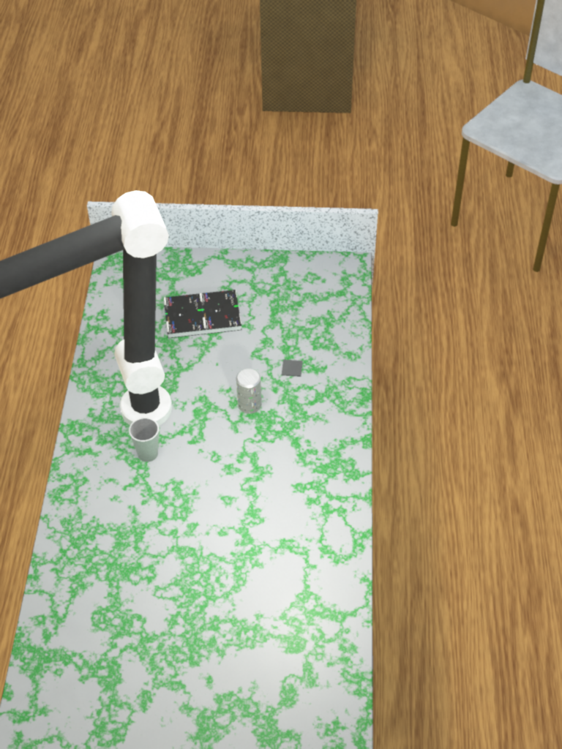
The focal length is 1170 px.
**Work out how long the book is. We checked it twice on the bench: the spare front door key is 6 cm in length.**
22 cm

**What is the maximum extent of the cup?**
12 cm

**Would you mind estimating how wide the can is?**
6 cm

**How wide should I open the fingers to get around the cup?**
7 cm

